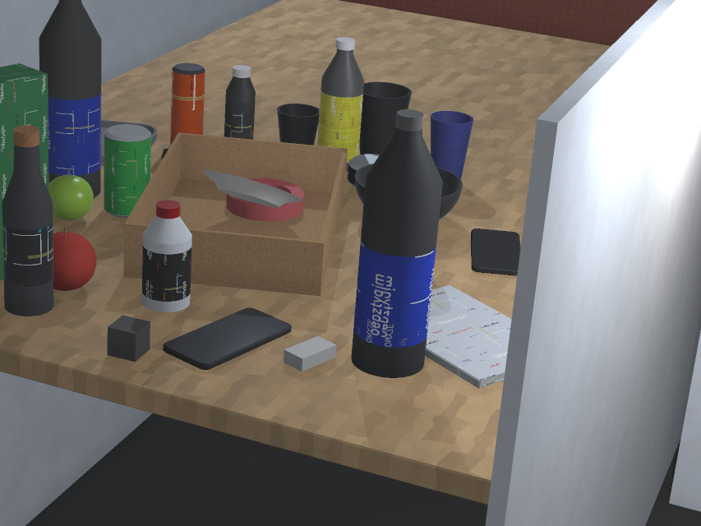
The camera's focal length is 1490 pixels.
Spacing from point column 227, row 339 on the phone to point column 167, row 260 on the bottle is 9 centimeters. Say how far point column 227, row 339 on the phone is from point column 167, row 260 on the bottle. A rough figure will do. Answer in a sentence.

You said it's 9 centimeters.

